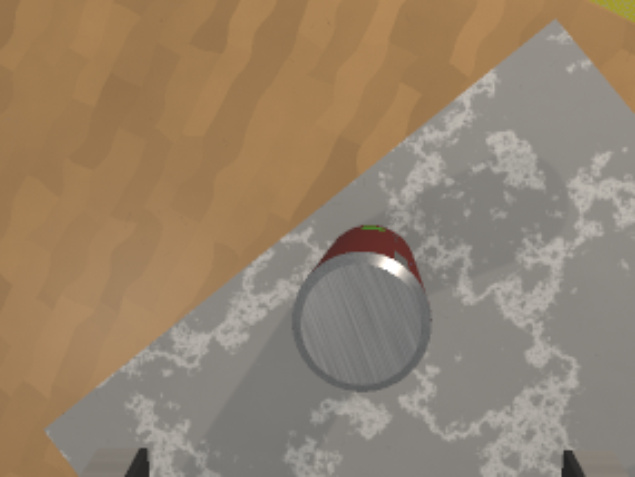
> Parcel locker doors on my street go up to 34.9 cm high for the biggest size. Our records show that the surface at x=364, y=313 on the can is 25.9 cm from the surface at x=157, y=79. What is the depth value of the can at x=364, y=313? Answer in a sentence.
The depth of the can at x=364, y=313 is 28.3 cm.
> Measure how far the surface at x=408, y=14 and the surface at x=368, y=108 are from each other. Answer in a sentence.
Measured in 3D, the distance from the surface at x=408, y=14 to the surface at x=368, y=108 is 7.2 cm.
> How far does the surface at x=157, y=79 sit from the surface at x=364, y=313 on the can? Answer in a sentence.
Taking depth into account, the surface at x=364, y=313 on the can and the surface at x=157, y=79 are 25.9 cm apart.
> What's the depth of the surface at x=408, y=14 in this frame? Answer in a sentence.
The camera depth at the surface at x=408, y=14 is 42.1 cm.
